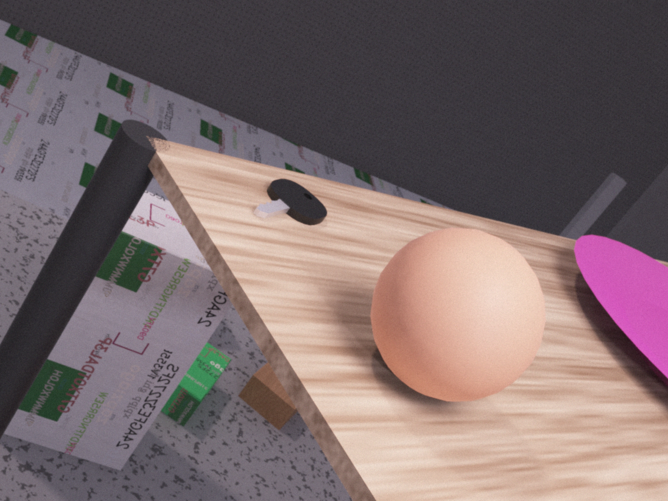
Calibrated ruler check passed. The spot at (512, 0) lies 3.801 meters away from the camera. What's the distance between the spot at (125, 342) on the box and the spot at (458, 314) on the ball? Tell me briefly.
I get 0.348 meters.

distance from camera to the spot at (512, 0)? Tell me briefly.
Based on your figure, 3.801 meters.

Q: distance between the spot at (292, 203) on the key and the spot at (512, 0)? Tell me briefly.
3.654 meters

